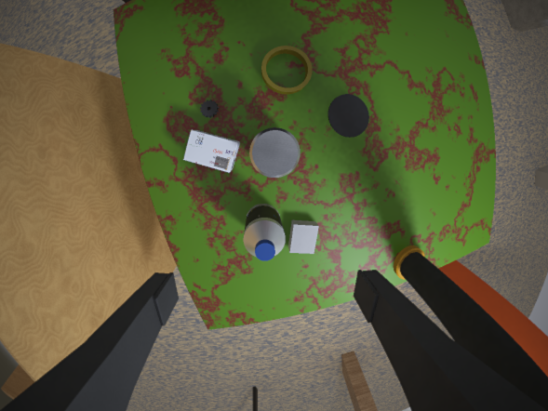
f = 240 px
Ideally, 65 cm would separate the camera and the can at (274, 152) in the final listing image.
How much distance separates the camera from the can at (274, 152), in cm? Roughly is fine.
~34 cm

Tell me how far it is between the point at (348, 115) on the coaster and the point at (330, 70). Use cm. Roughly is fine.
~10 cm

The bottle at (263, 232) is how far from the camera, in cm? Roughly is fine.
~37 cm

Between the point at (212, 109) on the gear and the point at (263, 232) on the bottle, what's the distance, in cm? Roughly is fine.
~24 cm

